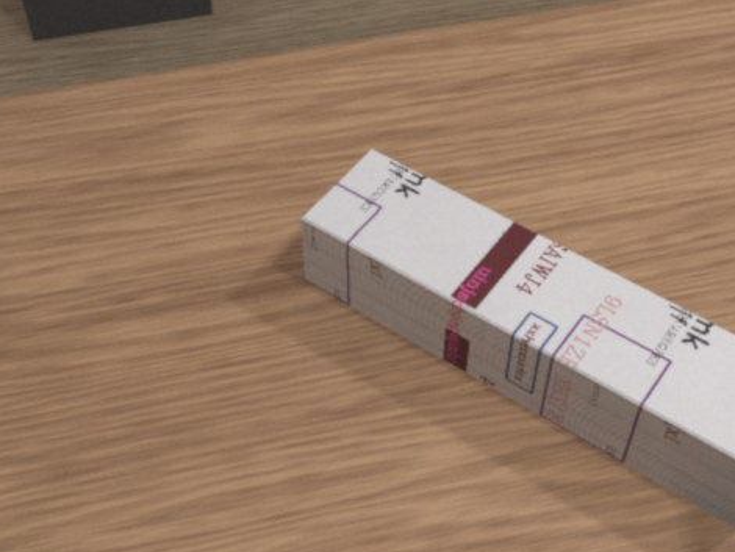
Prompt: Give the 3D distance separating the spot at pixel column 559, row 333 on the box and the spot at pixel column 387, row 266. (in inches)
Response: 2.7

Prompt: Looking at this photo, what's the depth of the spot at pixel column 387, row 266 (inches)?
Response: 17.4

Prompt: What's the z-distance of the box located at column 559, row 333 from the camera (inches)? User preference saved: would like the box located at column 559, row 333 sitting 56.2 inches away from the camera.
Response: 16.6

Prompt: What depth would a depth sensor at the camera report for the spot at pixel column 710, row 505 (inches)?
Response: 16.4

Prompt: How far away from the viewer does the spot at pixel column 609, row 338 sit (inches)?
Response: 16.5

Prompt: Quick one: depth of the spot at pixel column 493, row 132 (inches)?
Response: 21.4

